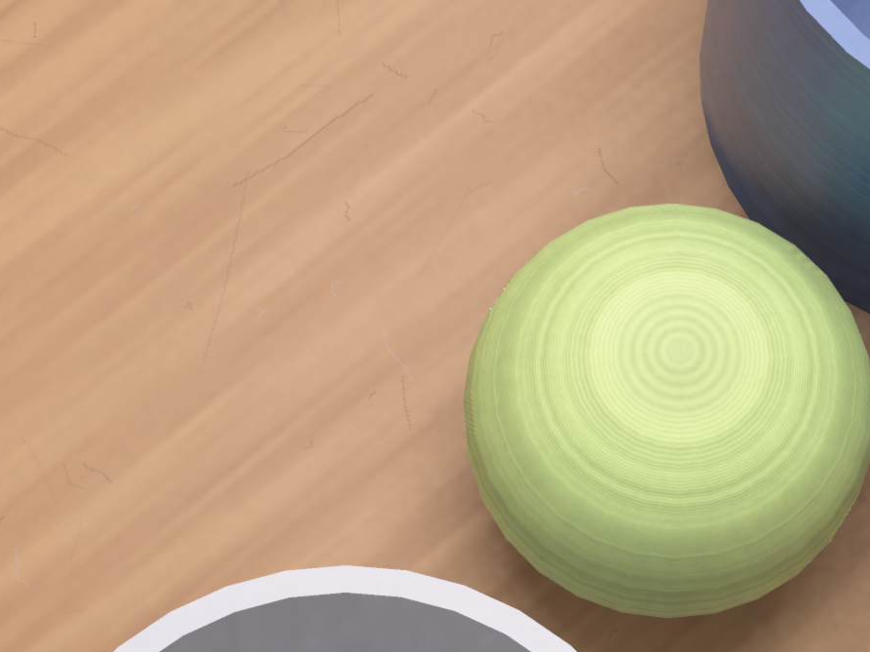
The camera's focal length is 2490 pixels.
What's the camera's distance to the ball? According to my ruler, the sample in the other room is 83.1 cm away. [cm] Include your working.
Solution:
True size ≈ 5.3 cm
Edge pixels: (524, 265), (815, 556)
Size in pixels = √((815 − 524)² + (556 − 265)²) = 412 px
Depth = focal length × true size / size in pixels = 2490 × 5.3 / 412 = 32.0 cm
